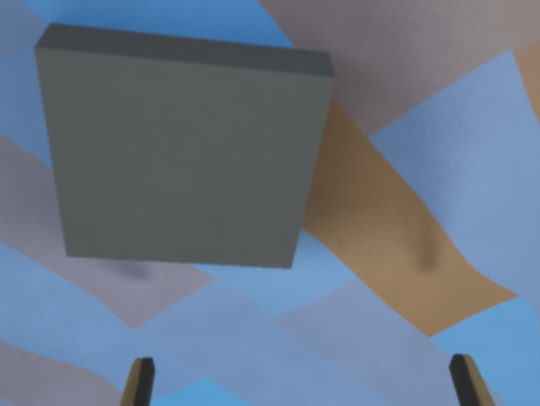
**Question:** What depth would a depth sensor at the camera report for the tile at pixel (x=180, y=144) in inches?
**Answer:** around 4 inches

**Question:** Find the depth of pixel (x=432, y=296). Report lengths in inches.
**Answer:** around 5.9 inches

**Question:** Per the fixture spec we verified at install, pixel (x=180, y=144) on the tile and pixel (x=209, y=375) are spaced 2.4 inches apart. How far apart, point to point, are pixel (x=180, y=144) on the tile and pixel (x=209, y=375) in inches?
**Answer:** 2.4 inches

